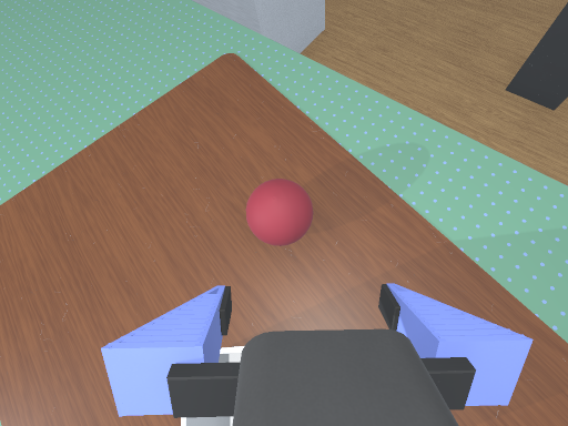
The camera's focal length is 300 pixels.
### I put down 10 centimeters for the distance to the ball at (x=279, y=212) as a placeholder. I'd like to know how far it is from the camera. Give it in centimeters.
23 centimeters

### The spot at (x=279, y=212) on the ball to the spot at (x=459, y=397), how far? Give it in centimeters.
15 centimeters

